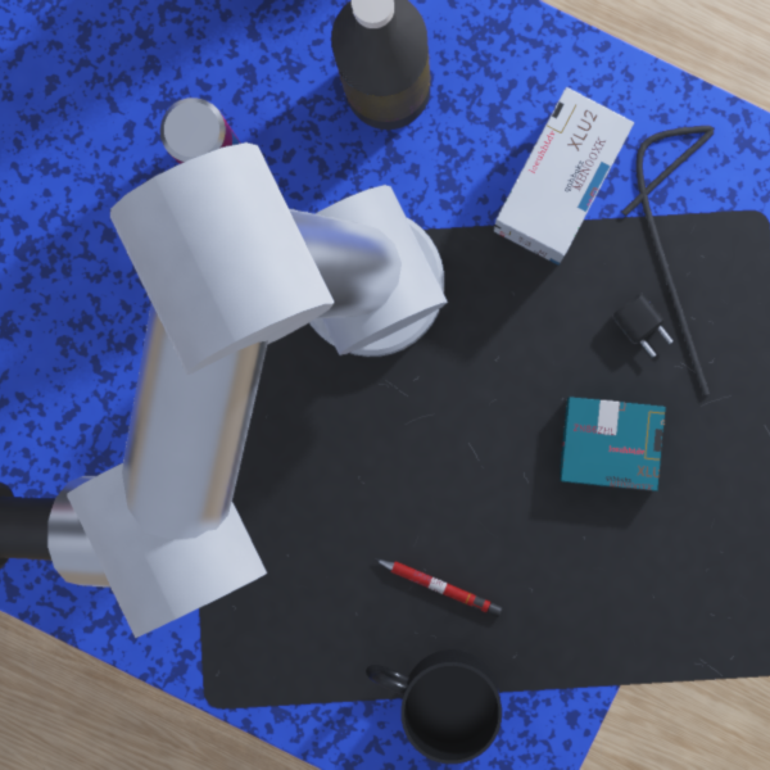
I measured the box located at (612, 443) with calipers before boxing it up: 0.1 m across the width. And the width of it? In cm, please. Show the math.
Actual span: about 10.0 cm (your figure)
Answer: 10.0 cm
